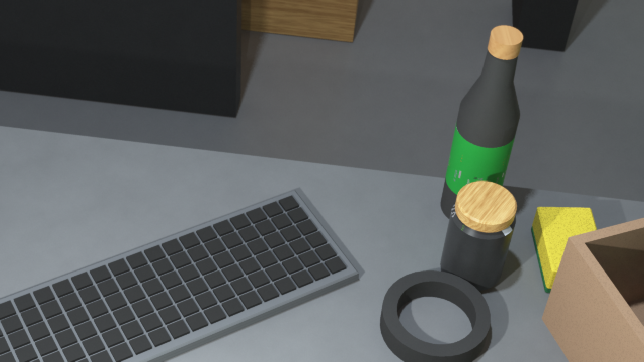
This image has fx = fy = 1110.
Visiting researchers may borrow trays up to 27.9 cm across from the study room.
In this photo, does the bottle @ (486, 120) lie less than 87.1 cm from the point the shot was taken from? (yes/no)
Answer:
No
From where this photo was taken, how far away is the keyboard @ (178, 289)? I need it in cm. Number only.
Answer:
106.2
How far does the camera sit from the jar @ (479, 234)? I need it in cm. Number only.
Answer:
104.4
